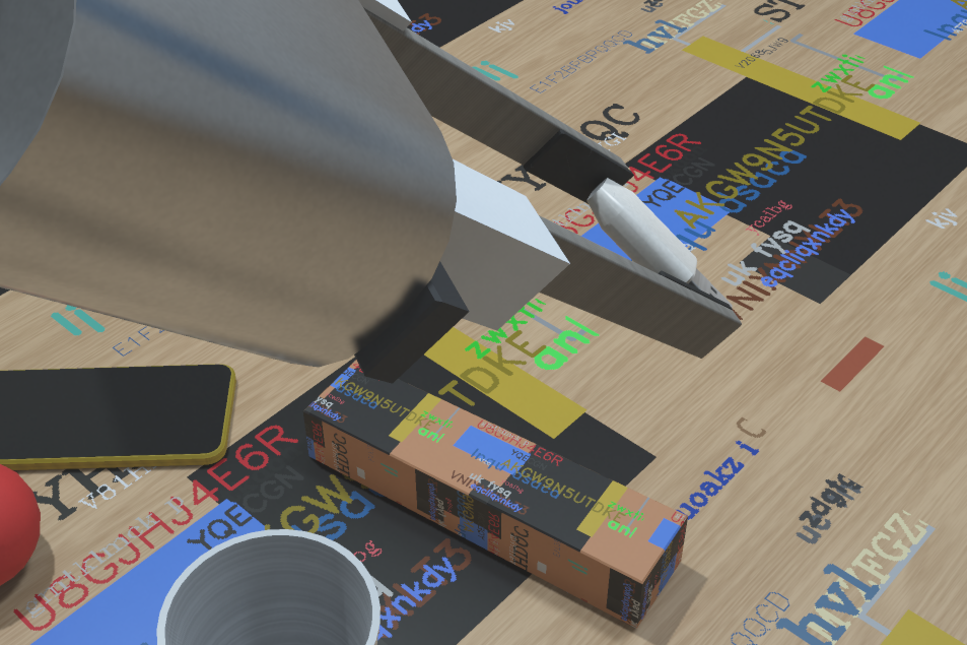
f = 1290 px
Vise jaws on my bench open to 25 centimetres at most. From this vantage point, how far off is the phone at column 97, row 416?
The z-distance from the camera to the phone at column 97, row 416 is 69.3 centimetres.

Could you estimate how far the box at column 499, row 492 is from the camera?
In camera coordinates, the box at column 499, row 492 has a depth of 61.1 centimetres.

